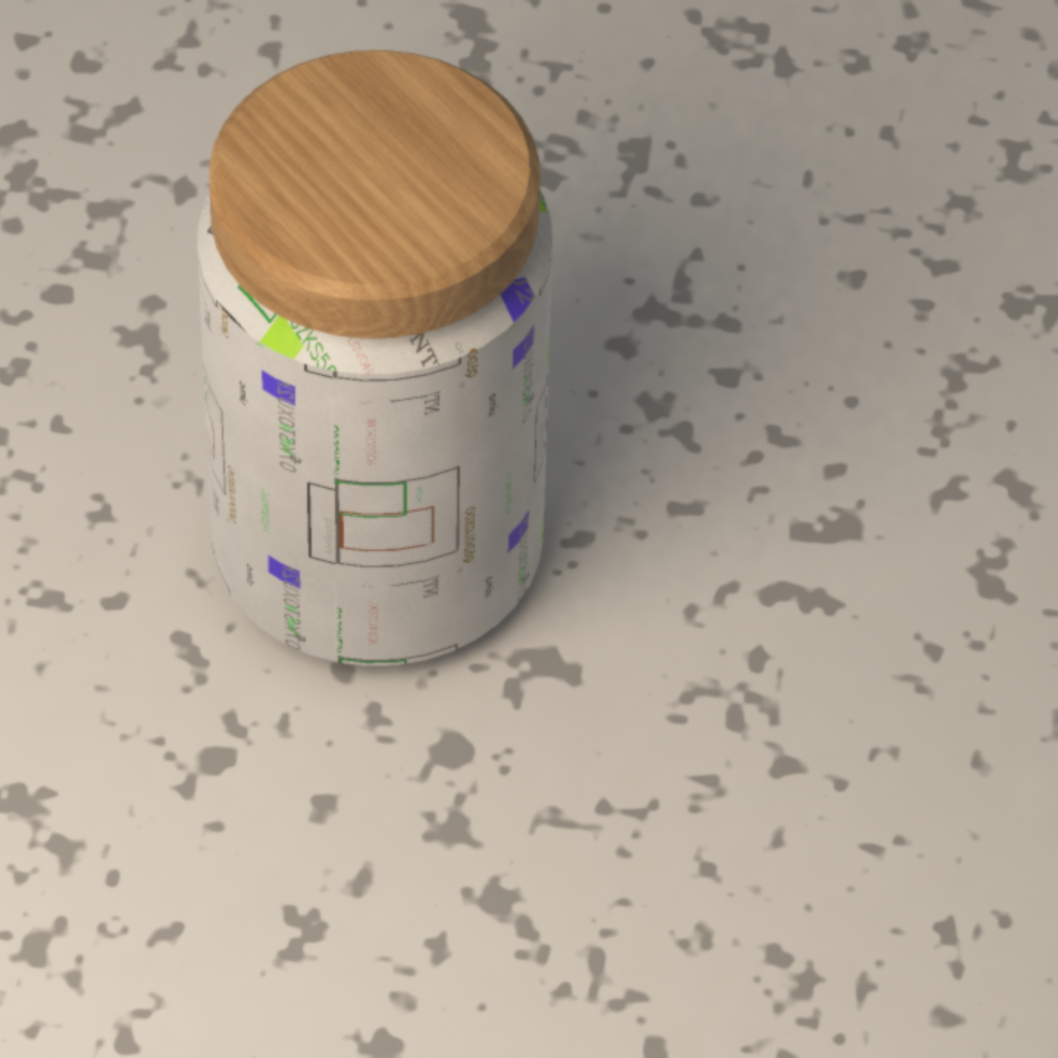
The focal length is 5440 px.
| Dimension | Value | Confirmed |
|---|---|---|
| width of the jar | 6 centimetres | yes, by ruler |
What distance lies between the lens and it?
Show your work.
True size ≈ 6.0 cm (as stated)
Opposite edges: (203, 357), (548, 357)
Size in pixels = 548 − 203 = 345 px
Distance = focal length × true size ÷ size in pixels = 5440 × 6.0 ÷ 345 = 94.6 cm
